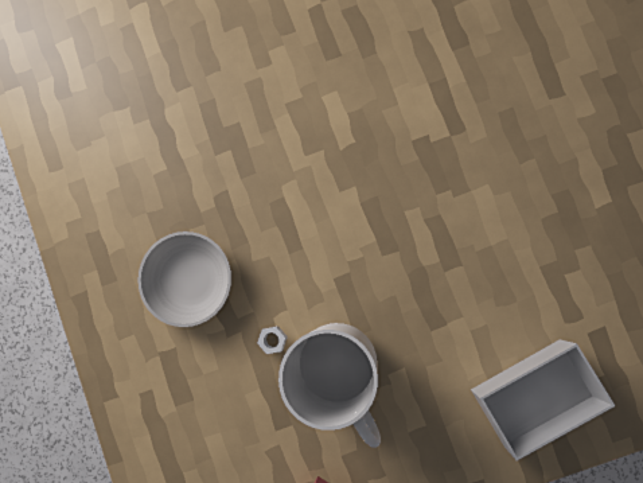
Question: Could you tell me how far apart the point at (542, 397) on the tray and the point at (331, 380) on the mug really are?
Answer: 21.5 cm

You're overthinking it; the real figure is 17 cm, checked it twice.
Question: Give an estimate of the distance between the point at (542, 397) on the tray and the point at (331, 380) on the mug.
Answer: 17 cm

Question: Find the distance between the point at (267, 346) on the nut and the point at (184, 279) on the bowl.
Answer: 9.2 cm

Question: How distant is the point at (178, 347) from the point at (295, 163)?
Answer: 18.7 cm

